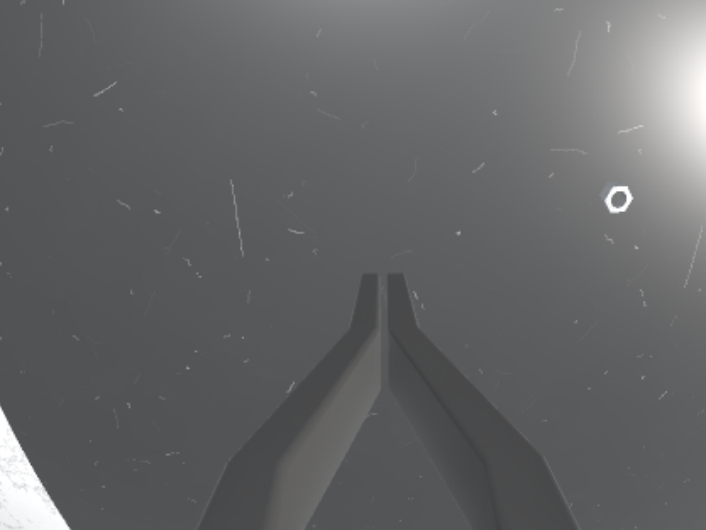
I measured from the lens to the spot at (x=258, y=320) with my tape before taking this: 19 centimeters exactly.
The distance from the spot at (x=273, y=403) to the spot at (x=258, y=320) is 4.5 centimeters.
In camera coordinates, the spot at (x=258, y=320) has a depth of 19 centimeters.
